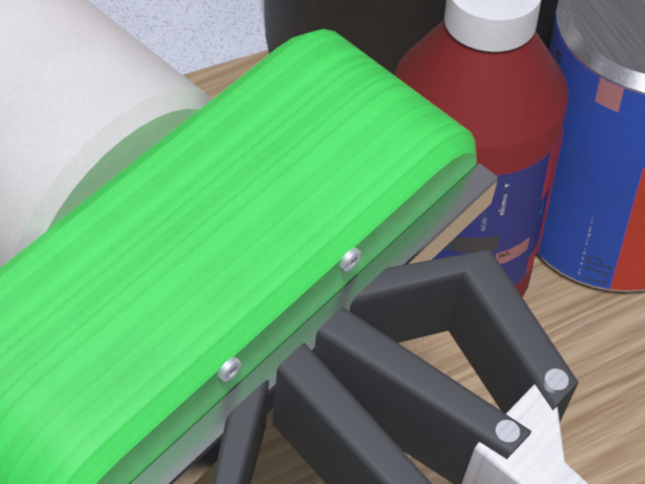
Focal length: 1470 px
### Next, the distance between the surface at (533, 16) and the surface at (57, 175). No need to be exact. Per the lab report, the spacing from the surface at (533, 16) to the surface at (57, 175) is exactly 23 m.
That 23 m doesn't fit this picture. I'd estimate 23 cm.

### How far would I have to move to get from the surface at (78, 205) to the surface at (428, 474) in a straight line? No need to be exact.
approximately 25 cm

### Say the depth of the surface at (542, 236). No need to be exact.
approximately 56 cm

